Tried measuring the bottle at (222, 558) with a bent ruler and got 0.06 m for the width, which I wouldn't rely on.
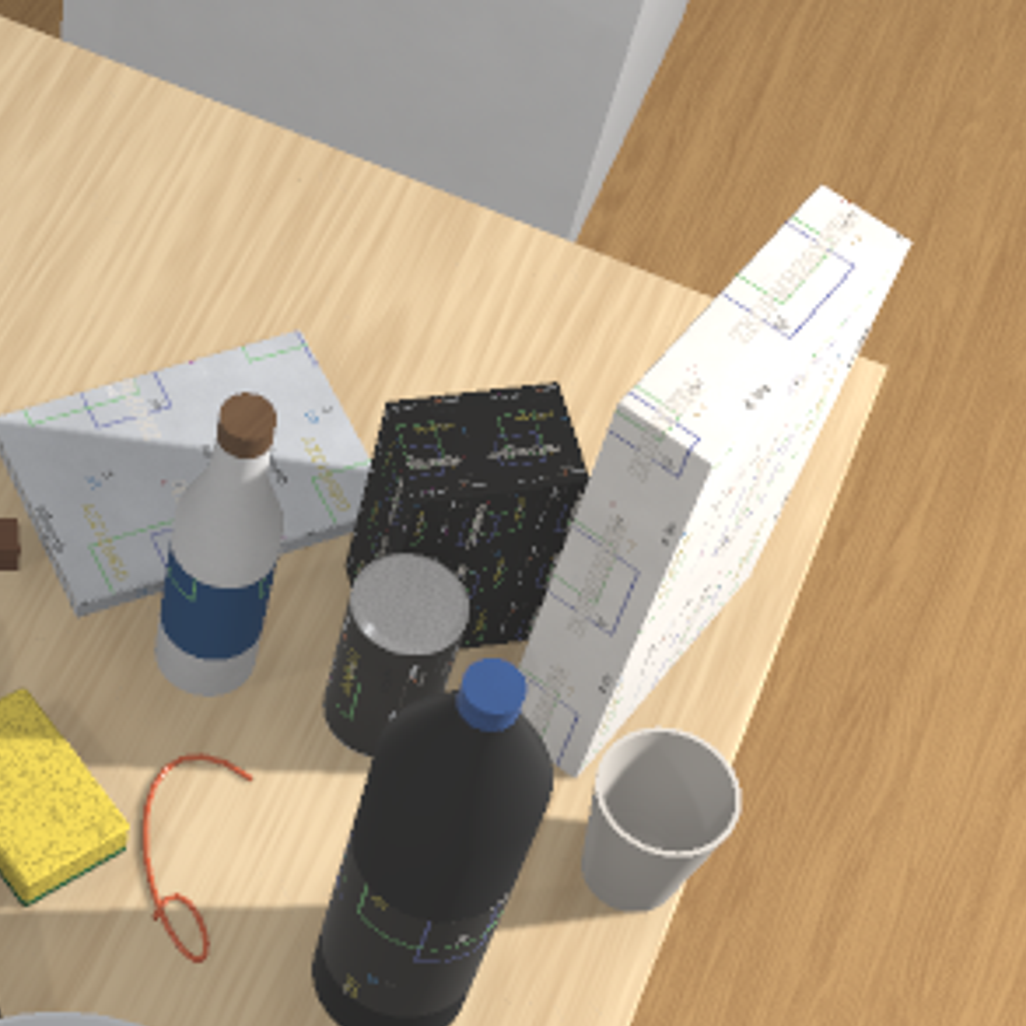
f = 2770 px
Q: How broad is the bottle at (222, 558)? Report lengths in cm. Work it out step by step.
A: Distance ~ 150.0 cm
Edge pixels: (171, 535), (278, 553)
Size in the image = sqrt((278 - 171)**2 + (553 - 535)**2) = 109 px
Actual size = distance * size in the image / focal length = 150.0 * 109 / 2770 = 5.9 cm
